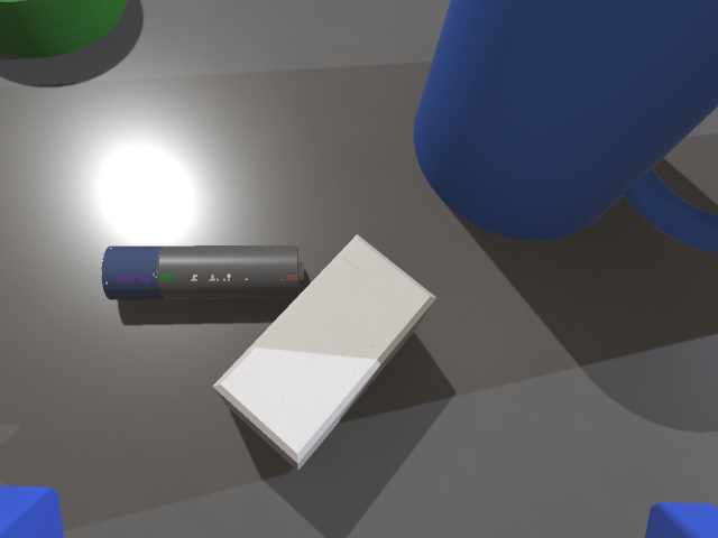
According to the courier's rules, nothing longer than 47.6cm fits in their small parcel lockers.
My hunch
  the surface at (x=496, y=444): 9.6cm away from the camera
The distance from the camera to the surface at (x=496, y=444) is 15.5cm.
